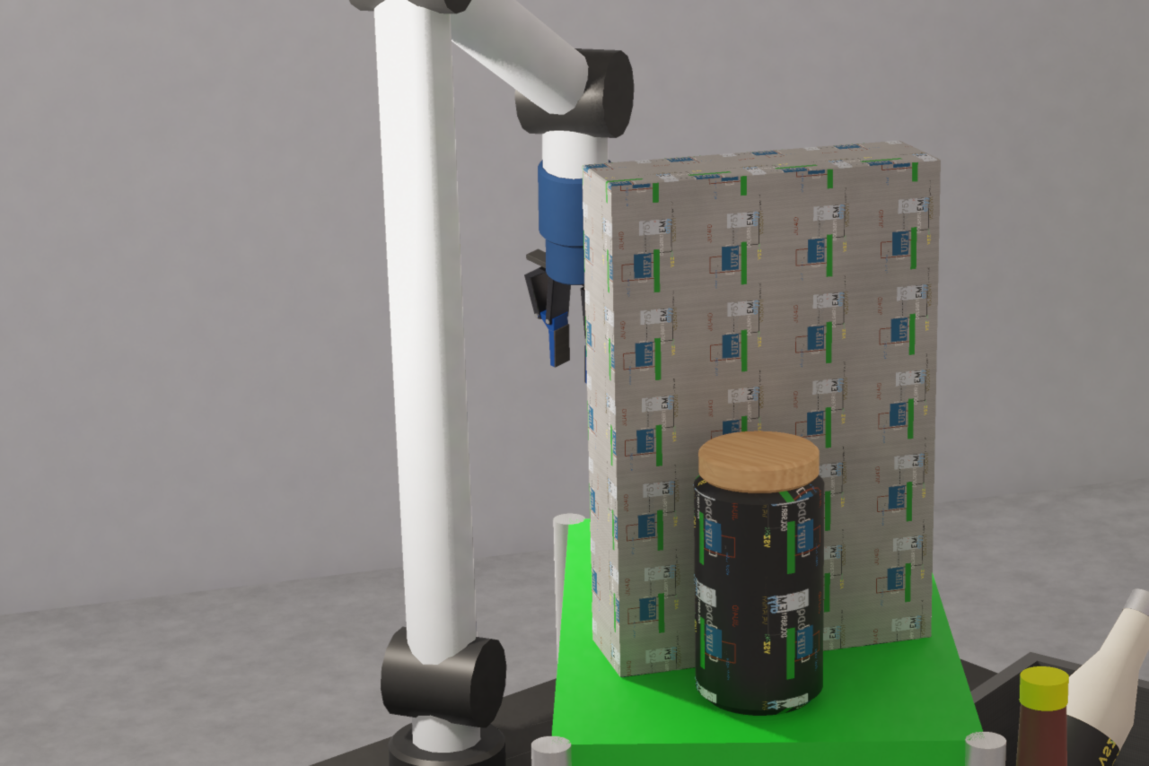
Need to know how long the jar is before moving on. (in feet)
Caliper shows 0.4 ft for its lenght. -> 0.4 ft end to end.
